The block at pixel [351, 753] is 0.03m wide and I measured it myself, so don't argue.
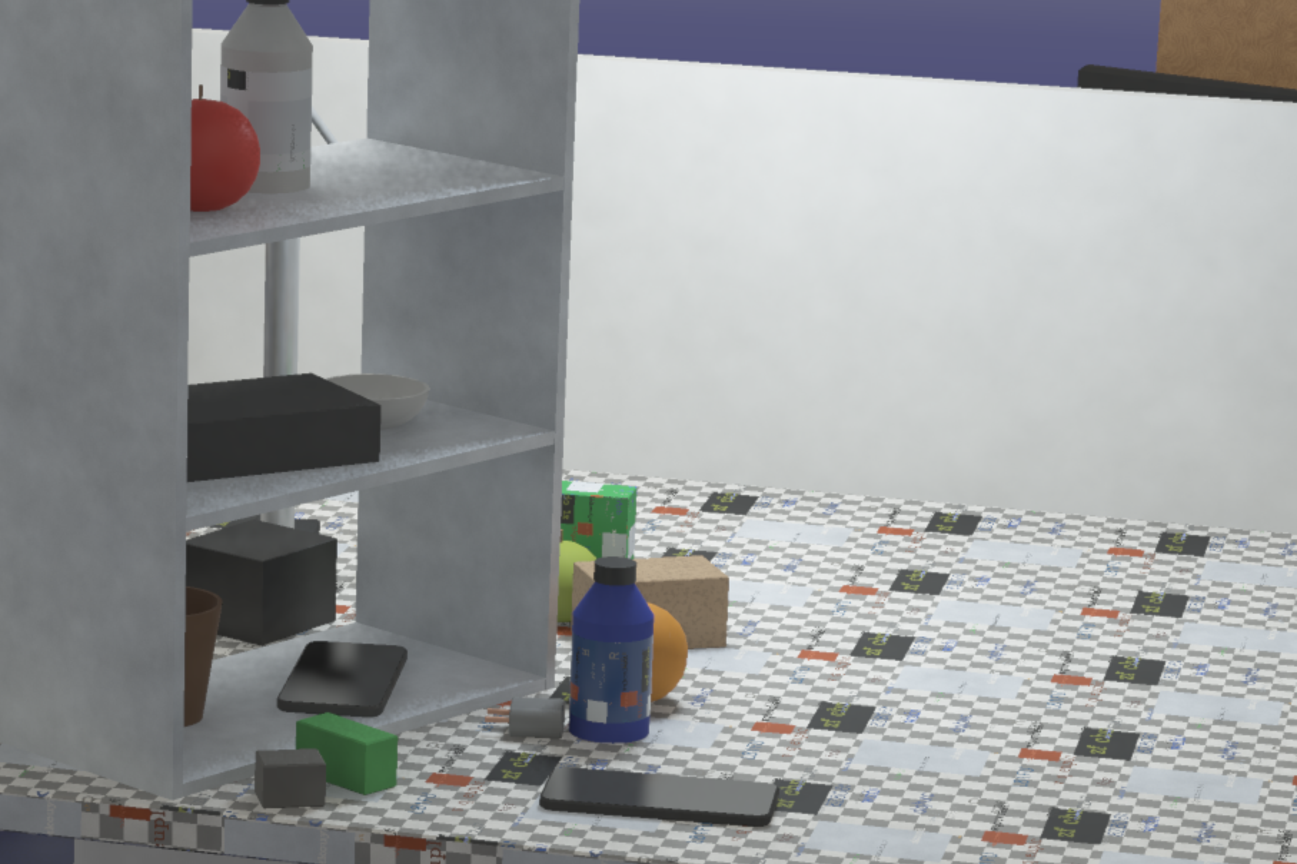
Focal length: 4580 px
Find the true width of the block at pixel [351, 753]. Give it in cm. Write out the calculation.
True size = 3.0 cm (given)
There's nothing to calculate: the width is 3.0 cm.
